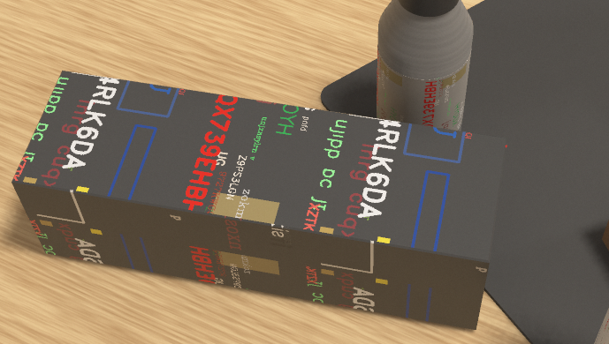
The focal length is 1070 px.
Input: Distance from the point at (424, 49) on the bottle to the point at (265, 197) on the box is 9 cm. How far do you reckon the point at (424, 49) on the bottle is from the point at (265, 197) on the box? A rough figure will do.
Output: 9 cm
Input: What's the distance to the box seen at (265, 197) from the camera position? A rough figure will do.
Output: ~43 cm
